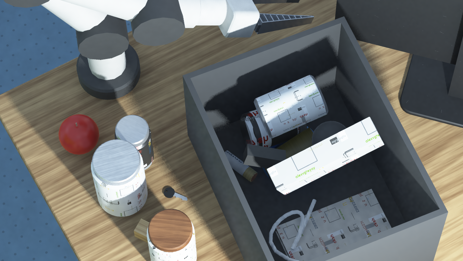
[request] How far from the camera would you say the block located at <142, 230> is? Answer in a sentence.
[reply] I'd estimate 2.47 m.
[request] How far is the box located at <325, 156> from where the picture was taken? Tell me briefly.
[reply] Maybe 2.29 m.
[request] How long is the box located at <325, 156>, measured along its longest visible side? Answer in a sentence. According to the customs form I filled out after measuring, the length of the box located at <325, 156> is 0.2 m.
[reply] It's 0.2 m long.
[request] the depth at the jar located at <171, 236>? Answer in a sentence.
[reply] The depth is 2.5 m.
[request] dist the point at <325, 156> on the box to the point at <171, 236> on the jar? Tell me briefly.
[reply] Straight line: 0.31 m.
